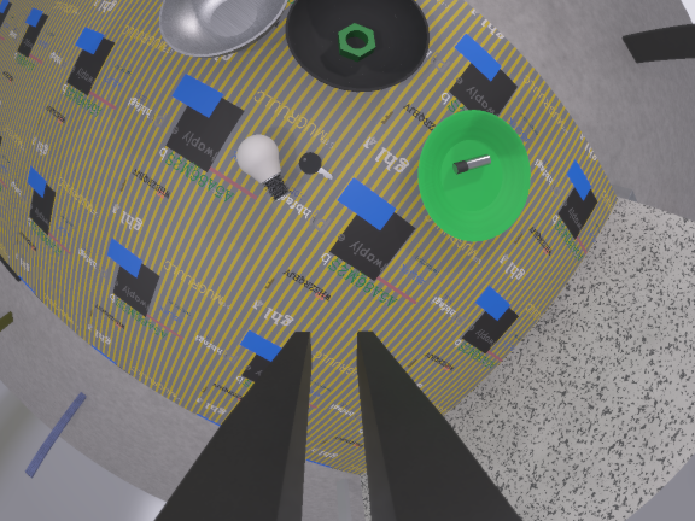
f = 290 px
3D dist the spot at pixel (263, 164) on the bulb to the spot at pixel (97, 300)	39 cm
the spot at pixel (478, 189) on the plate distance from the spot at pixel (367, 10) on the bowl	27 cm
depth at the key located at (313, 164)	31 cm
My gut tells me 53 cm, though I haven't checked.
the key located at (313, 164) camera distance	31 cm
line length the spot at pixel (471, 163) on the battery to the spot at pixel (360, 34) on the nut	20 cm
